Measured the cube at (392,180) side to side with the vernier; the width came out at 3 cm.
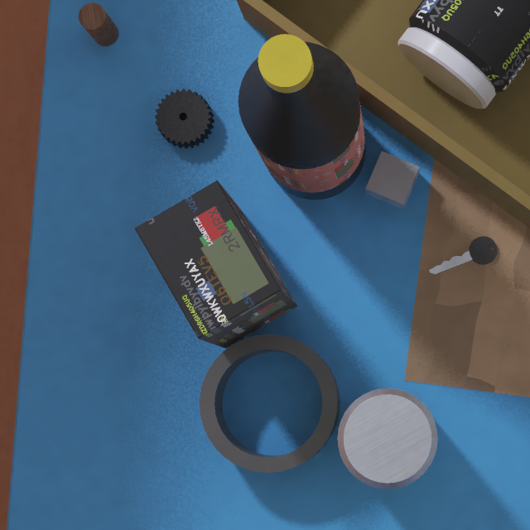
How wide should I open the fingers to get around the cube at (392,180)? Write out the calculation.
Physical size ≈ 3.0 cm (your figure)
There's nothing to calculate: the width is 3.0 cm.
